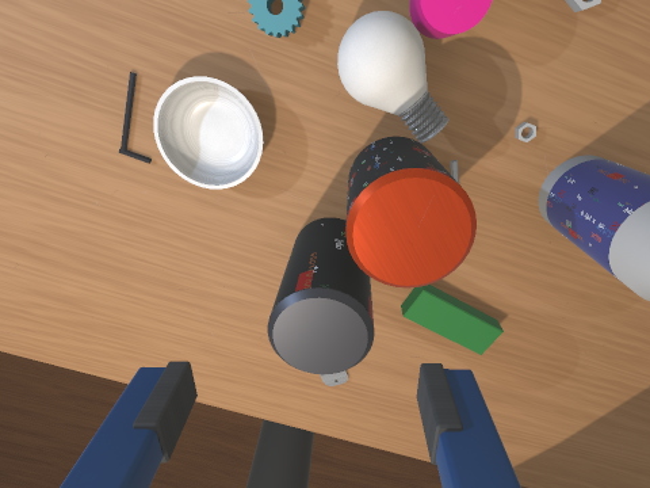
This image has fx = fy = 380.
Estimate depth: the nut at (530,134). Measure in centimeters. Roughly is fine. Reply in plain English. 28 cm.
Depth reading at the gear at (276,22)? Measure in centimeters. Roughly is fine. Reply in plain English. Close to 25 cm.
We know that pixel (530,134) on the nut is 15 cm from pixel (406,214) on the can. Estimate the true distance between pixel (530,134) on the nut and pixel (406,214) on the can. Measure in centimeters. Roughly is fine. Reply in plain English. Based on your figure, 15 cm.
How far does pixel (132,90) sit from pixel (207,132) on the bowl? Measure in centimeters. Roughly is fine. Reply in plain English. It comes to 6 cm.
